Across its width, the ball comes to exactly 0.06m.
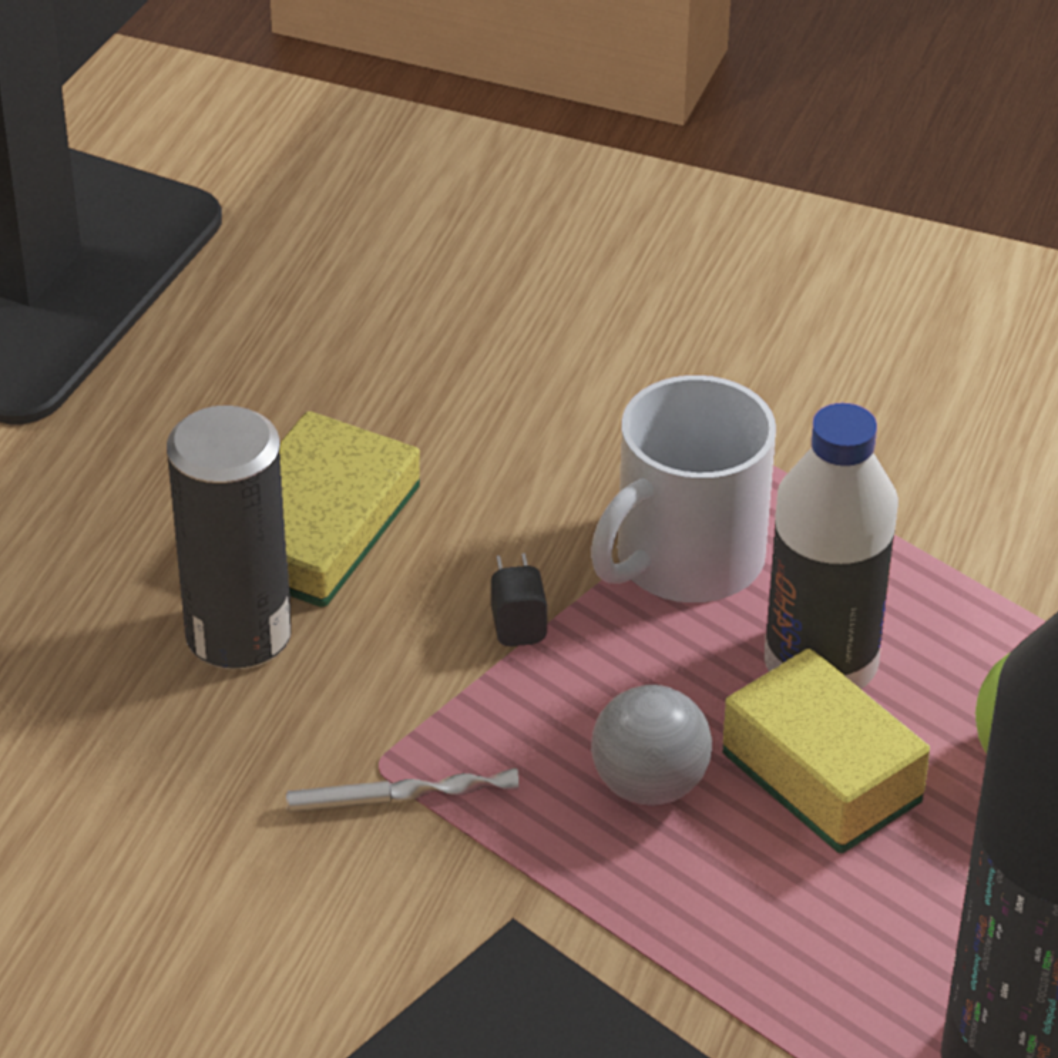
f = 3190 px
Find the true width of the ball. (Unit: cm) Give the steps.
True size = 6.0 cm (your figure)
So the width is 6.0 cm.
